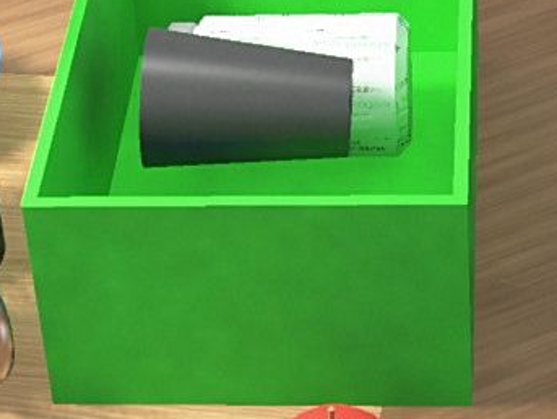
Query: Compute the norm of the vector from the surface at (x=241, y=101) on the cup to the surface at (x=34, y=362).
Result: 6.4 inches
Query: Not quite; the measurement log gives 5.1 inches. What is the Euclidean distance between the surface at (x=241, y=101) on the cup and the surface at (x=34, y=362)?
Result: 5.1 inches
